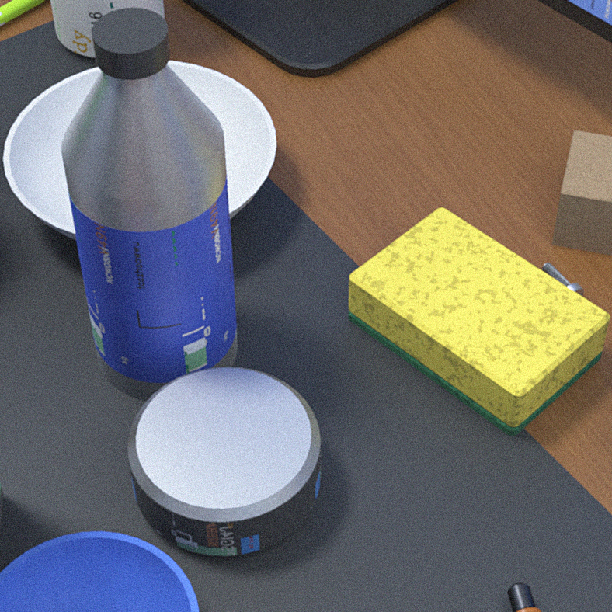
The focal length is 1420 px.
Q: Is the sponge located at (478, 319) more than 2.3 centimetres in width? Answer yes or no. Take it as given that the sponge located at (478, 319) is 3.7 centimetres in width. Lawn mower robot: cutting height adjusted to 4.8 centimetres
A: yes
